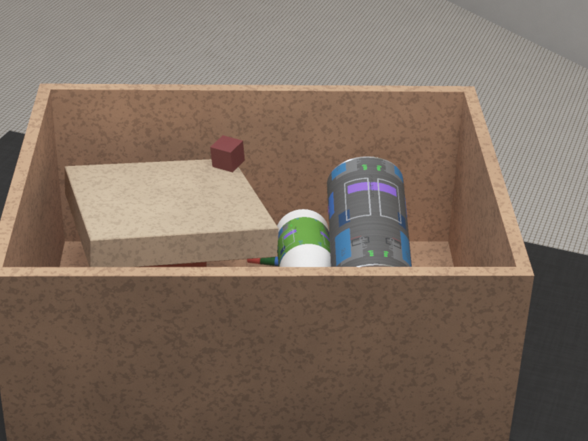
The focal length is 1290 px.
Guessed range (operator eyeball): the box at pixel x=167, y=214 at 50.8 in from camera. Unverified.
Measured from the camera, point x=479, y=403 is 39.8 in away.
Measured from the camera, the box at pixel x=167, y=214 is 42.1 in away.
